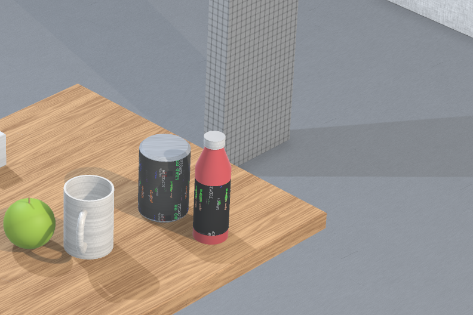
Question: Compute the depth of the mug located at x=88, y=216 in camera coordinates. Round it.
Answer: The camera is separated from the mug located at x=88, y=216 by 3.1 m.

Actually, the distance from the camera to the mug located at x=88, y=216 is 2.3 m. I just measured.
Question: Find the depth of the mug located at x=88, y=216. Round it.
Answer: The depth of the mug located at x=88, y=216 is 2.3 m.

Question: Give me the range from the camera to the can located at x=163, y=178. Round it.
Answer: The depth of the can located at x=163, y=178 is 2.4 m.

